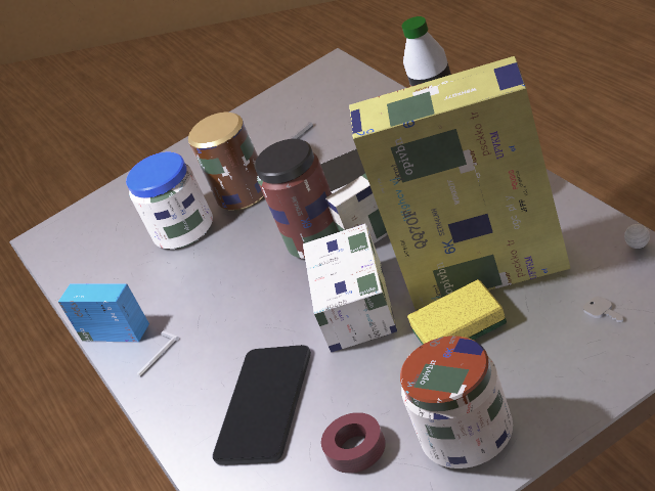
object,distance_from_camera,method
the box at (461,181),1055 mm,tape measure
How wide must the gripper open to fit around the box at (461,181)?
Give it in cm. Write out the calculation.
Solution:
Depth ≈ 105.5 cm, as given
Opposite edges: (378, 209), (544, 161)
Apparent size = √((544 - 378)² + (209 - 161)²) = 173 px
Focal length ≈ 1180 px
True size = depth · apparent size / focal length = 105.5 · 173 / 1180 = 15.5 cm
